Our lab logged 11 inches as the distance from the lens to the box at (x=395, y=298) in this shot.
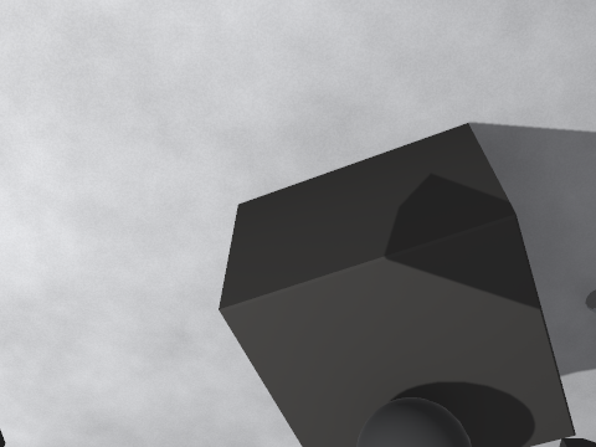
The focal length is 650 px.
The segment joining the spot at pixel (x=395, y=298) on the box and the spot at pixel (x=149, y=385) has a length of 9 inches.
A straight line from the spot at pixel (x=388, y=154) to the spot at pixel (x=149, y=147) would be 5 inches long.
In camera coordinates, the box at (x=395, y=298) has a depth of 11 inches.
